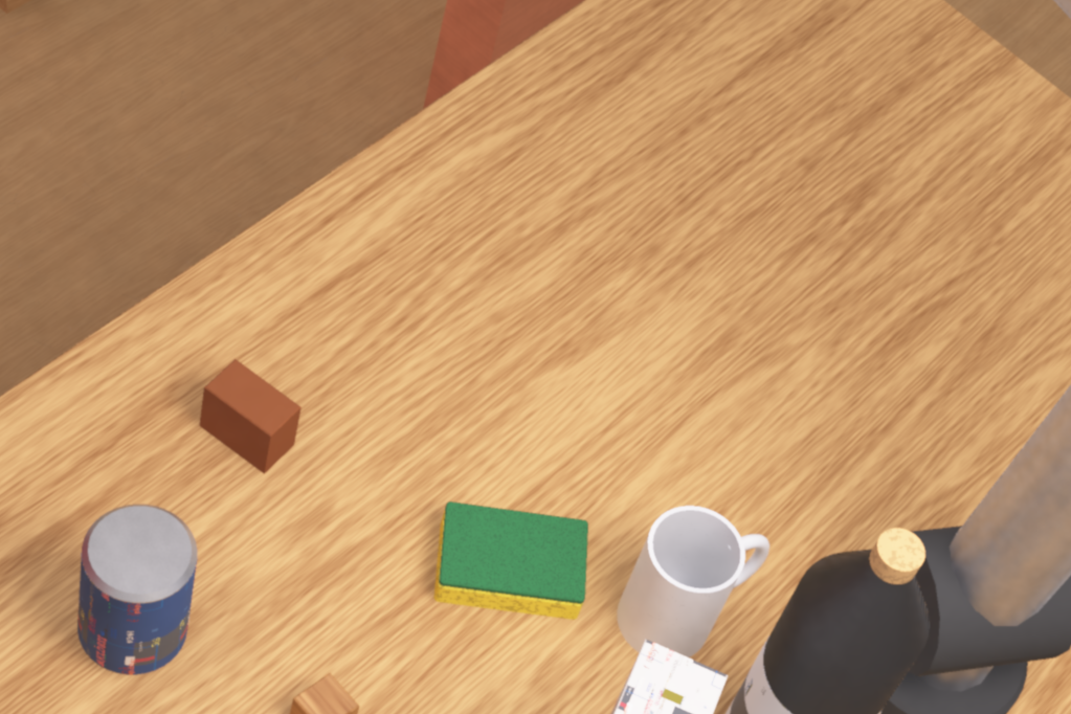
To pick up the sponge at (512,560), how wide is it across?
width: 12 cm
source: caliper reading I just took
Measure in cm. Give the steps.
Real size ~ 12.0 cm, as given
So the width is 12.0 cm.
